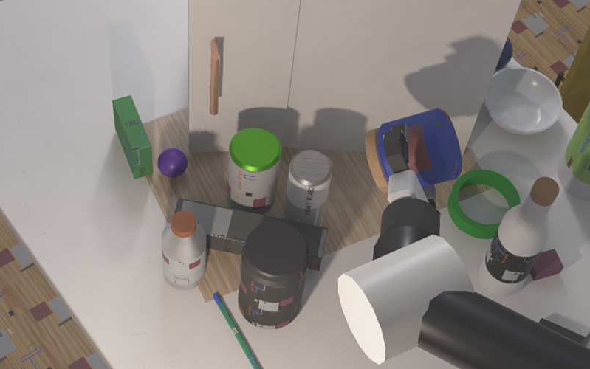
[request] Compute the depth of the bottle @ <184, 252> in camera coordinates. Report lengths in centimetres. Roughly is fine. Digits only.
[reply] 140
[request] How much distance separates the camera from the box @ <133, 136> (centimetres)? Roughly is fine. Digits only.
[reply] 151
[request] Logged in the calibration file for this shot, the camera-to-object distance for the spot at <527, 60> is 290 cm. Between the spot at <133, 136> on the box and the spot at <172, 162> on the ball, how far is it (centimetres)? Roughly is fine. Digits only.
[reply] 6
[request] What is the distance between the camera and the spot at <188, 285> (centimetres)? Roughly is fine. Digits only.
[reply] 148
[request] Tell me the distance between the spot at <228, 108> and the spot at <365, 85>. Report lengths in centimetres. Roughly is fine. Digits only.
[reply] 18
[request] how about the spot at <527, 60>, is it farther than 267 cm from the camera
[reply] Yes
